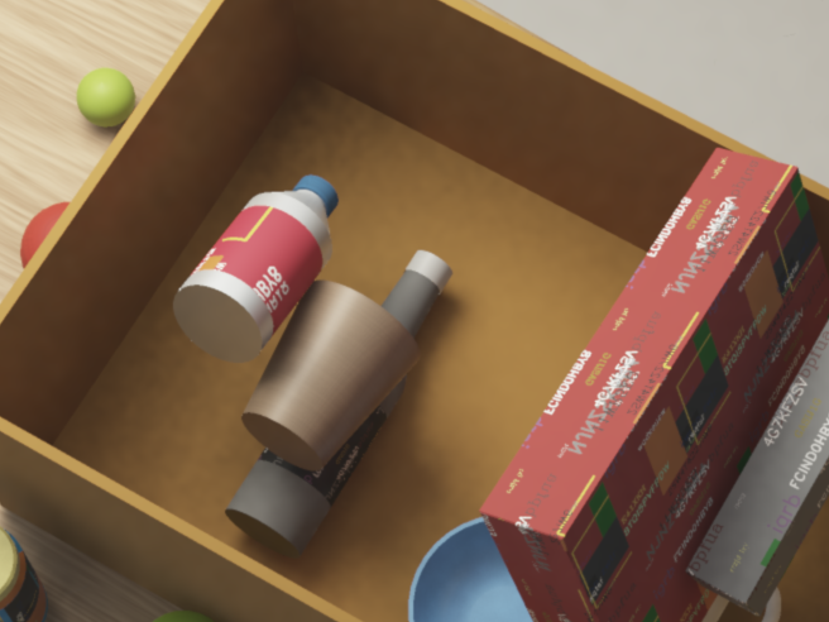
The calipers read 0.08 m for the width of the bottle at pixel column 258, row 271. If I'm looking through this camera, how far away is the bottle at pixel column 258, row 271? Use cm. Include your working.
Physical size = 8.0 cm (as stated)
Opposite edges: (224, 234), (303, 295)
Size in pixels = sqrt((303 - 224)^2 + (295 - 234)^2) = 100 px
Focal length: about 2620 px
Distance = focal length * physical size / size in pixels = 2620 * 8.0 / 100 = 209.6 cm
